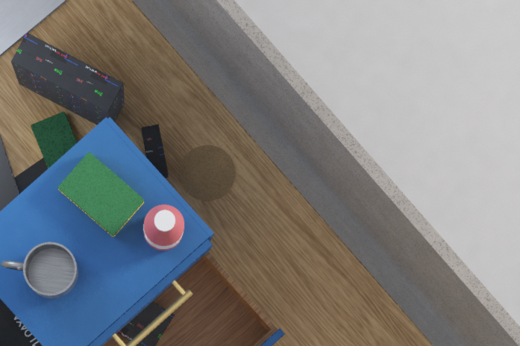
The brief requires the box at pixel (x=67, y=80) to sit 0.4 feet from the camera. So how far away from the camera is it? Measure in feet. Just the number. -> 13.5
